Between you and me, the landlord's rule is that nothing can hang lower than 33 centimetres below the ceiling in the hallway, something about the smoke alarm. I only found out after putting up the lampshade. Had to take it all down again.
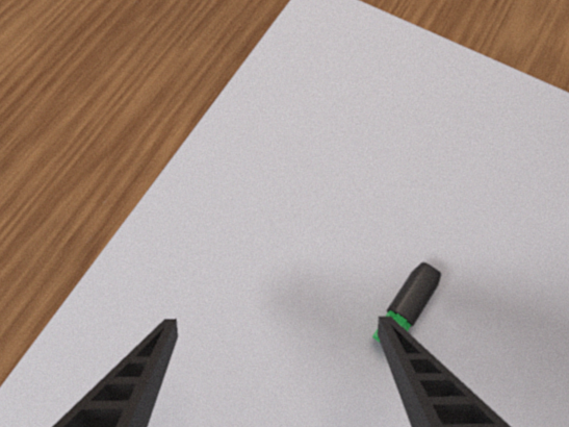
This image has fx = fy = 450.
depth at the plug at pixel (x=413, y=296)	21.9 centimetres
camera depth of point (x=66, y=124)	26.1 centimetres
